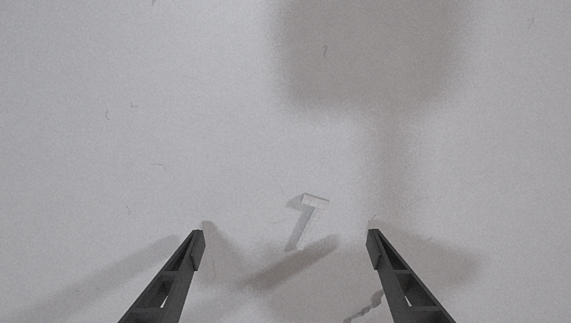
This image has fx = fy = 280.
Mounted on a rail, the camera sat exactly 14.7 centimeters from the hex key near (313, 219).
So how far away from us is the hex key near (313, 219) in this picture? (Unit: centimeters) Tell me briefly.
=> It's 14.7 centimeters.
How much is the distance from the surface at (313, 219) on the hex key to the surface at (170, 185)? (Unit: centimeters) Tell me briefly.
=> It comes to 7.4 centimeters.
